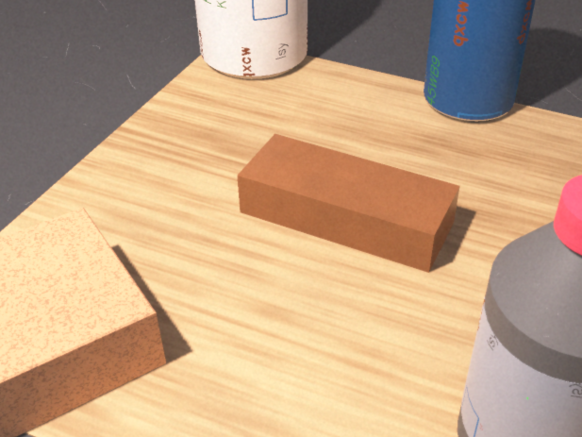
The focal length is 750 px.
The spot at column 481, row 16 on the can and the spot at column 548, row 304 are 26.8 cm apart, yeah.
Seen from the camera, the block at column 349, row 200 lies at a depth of 41.3 cm.
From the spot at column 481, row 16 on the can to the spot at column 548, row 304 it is 26.8 cm.
